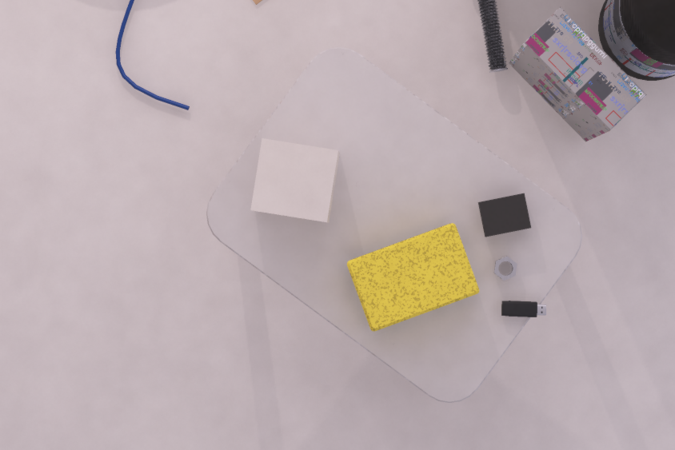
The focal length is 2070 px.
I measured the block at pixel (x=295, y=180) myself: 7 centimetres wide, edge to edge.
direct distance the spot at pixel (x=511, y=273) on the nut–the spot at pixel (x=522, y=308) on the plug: 3 centimetres
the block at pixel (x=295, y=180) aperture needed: 7 centimetres
